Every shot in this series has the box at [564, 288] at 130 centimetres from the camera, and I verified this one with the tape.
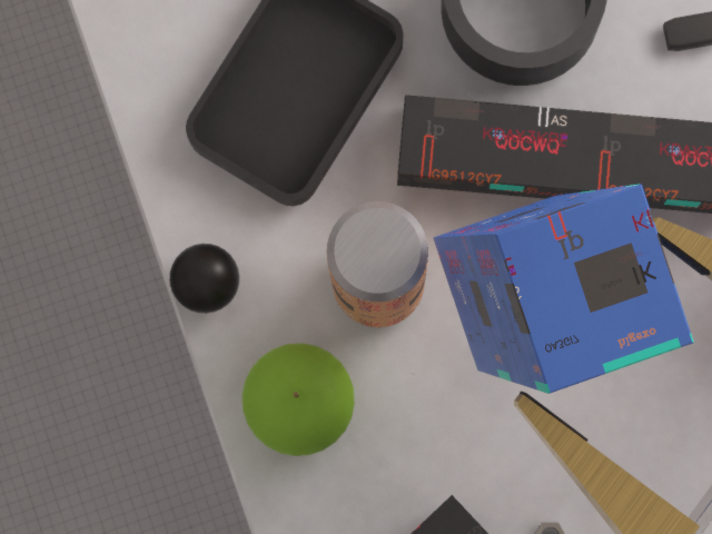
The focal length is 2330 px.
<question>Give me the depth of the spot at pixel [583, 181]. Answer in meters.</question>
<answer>1.704</answer>
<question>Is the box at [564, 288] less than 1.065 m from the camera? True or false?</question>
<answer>false</answer>
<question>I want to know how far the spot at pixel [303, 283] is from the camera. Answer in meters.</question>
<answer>1.746</answer>
